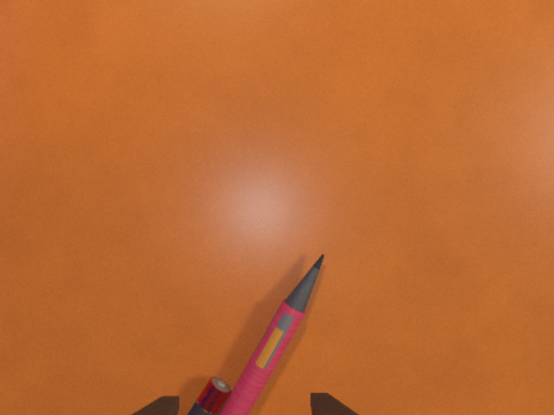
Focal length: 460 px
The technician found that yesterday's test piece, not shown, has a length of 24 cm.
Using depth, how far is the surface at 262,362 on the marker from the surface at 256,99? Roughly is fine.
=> Estimated: 15 cm.
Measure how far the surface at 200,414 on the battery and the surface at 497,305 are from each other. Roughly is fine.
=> It's about 19 cm.
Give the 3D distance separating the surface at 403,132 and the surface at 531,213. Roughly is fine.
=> Roughly 9 cm in a straight line.
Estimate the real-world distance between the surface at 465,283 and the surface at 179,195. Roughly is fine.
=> I get 18 cm.
